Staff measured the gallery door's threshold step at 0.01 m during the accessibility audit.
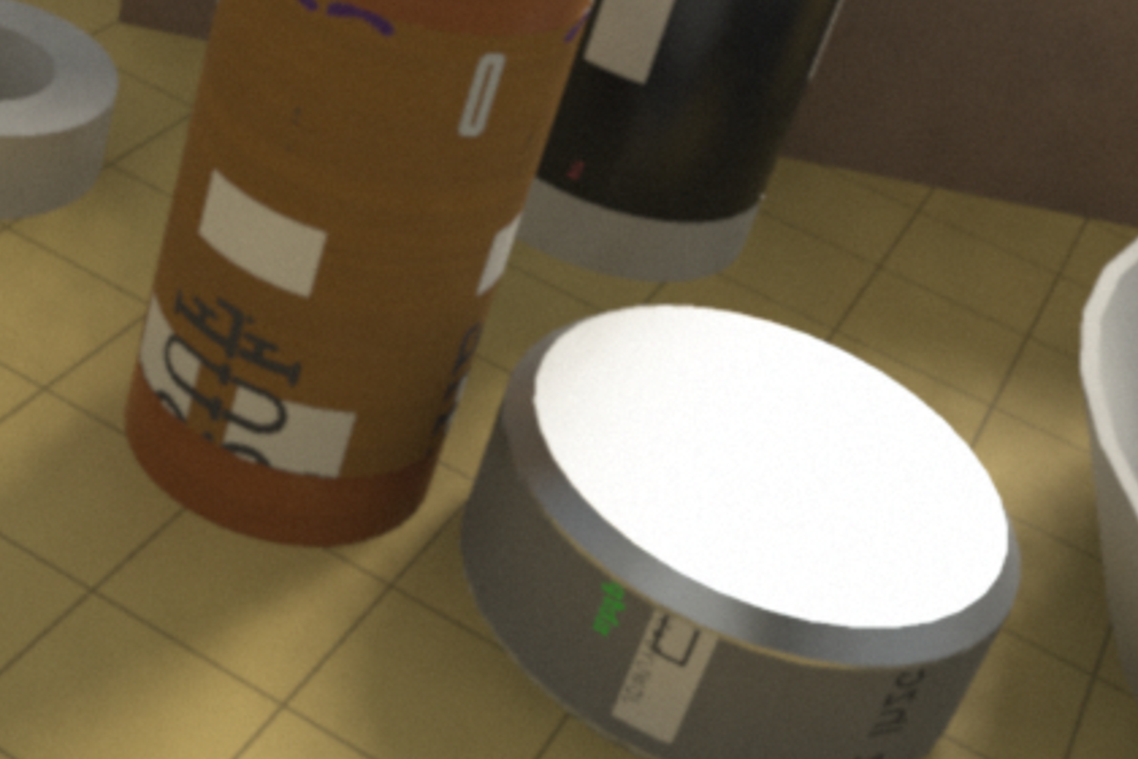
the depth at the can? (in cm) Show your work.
Actual size ≈ 8.0 cm
Endpoints: (495, 423), (971, 677)
Size in the image = √((971 - 495)² + (677 - 423)²) = 540 px
Focal length ≈ 2070 px
Distance from the camera = focal length · actual size / size in the image = 2070 · 8.0 / 540 = 30.7 cm
